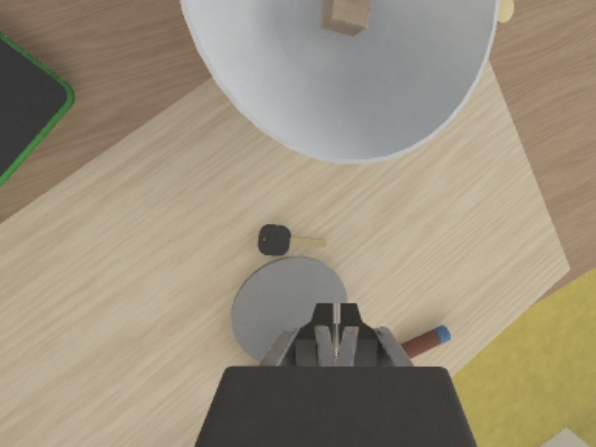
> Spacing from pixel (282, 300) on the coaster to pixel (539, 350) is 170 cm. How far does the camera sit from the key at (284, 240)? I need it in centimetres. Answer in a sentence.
The camera is 28.2 cm from the key at (284, 240).
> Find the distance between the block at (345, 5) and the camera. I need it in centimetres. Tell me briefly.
Depth: 22.5 cm.
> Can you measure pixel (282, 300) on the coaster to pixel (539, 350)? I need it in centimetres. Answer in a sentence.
It's 170 cm, as stated.
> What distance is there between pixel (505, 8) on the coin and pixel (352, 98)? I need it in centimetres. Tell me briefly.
Straight line: 15.9 cm.
